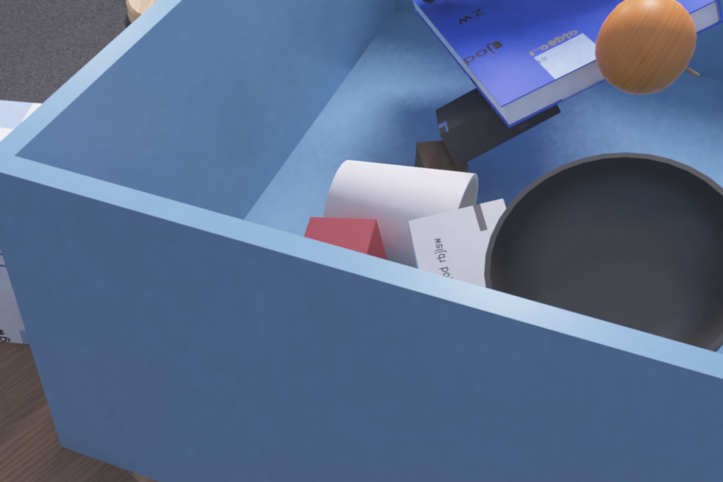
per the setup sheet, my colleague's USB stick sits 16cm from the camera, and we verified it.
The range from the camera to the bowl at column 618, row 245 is 50.3cm.
